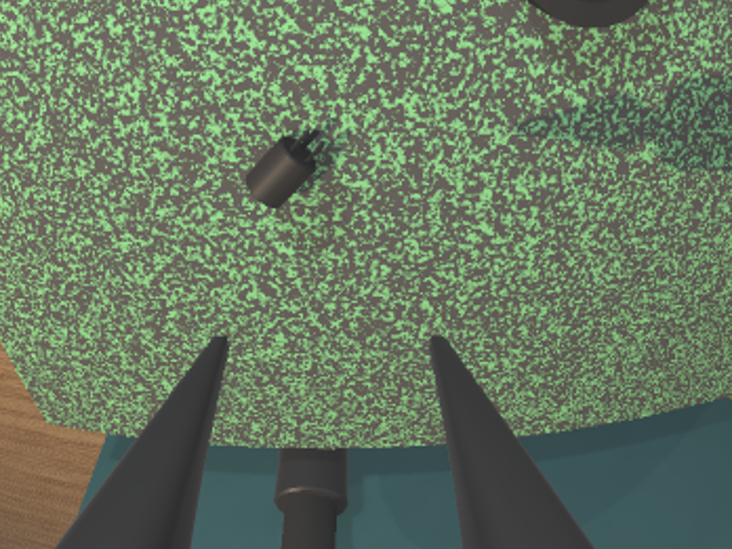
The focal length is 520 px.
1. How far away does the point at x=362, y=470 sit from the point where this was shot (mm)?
about 708 mm
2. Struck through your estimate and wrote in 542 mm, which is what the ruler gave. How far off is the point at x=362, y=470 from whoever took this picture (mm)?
542 mm
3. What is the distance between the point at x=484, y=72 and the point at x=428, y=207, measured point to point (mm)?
about 81 mm
